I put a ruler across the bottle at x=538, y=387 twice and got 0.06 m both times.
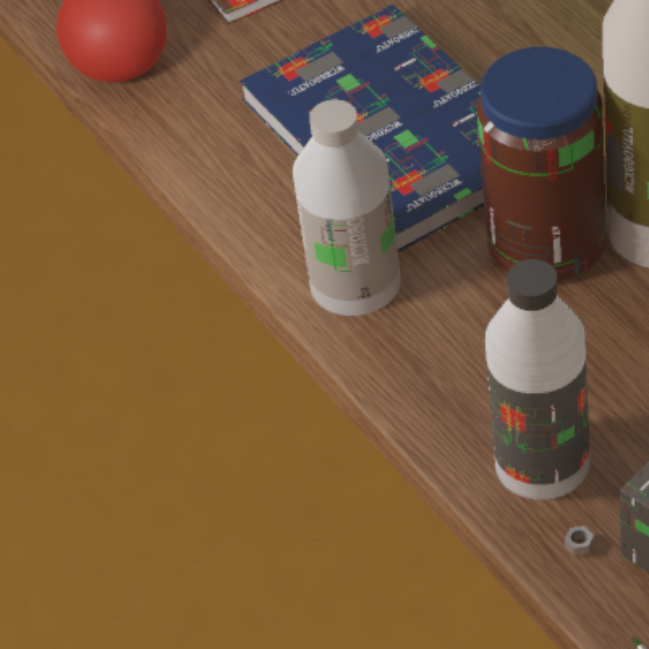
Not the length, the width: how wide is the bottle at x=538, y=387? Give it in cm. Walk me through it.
Physical size ≈ 6.0 cm (your figure)
No estimate is needed, so the answer is 6.0 cm.
